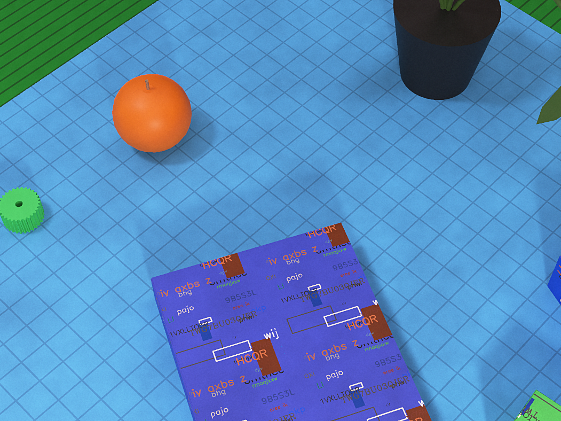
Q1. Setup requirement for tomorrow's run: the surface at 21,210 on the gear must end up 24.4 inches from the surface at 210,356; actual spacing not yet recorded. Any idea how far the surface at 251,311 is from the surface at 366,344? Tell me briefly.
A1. About 3.4 inches apart.

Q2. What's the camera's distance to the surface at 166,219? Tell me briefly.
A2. About 32.3 inches.

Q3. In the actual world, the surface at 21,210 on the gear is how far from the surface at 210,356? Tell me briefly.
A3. Roughly 8.1 inches.

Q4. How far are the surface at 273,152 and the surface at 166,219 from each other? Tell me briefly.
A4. About 4.3 inches.

